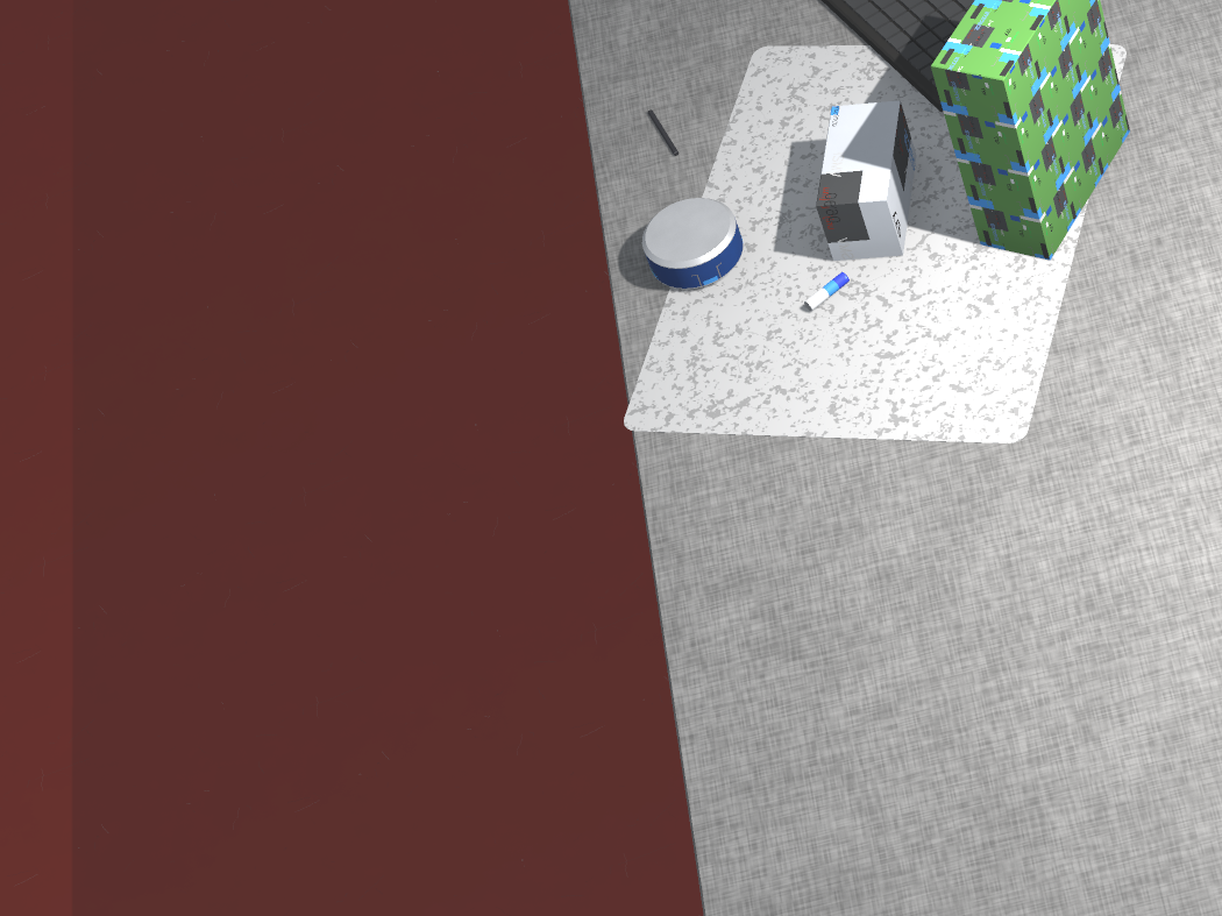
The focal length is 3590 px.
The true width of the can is 0.08 m.
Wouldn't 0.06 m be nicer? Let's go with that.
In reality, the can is 0.08 m wide.
